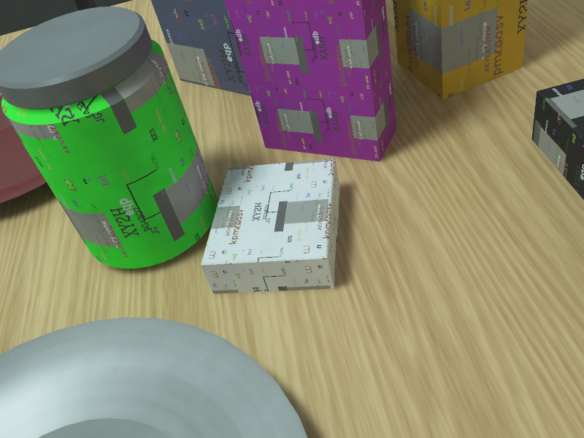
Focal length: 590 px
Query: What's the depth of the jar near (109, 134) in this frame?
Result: roughly 294 mm
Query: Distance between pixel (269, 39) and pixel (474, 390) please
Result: roughly 231 mm
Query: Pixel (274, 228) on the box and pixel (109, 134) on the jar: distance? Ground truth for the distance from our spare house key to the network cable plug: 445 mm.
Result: roughly 100 mm
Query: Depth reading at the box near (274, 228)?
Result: roughly 329 mm
